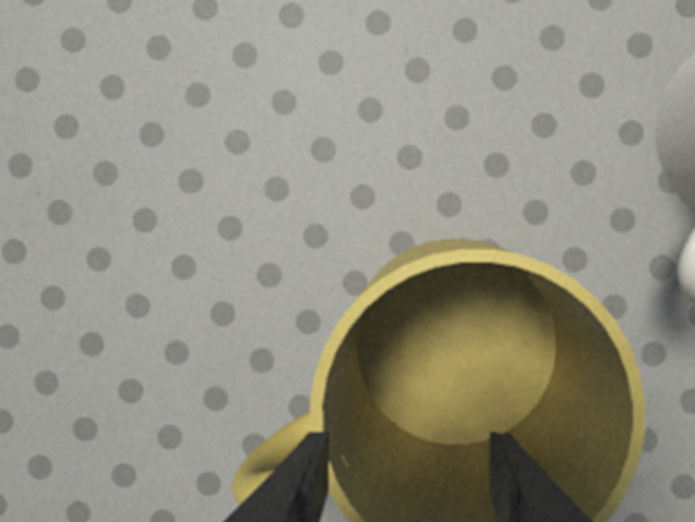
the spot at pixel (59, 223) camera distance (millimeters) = 258
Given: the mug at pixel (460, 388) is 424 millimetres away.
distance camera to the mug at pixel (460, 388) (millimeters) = 424
